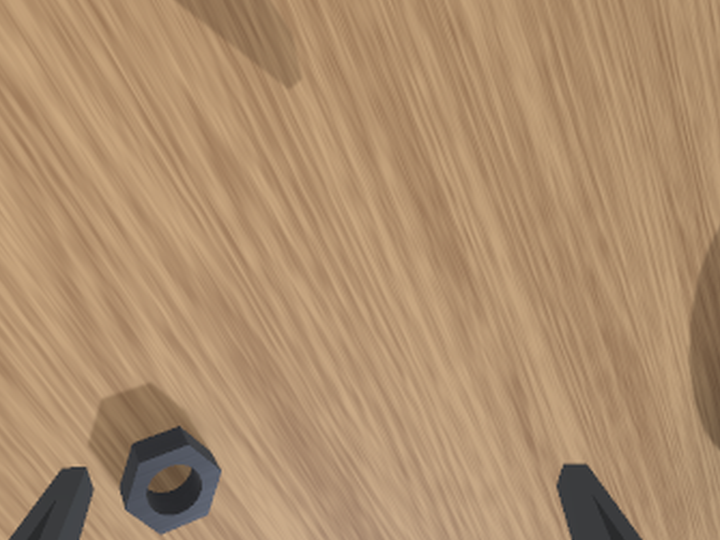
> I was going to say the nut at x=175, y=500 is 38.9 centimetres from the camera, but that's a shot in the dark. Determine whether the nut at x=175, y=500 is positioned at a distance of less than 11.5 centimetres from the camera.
No.
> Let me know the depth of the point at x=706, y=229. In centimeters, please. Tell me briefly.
Along the camera's viewing axis, the point at x=706, y=229 is 22.9 centimetres out.
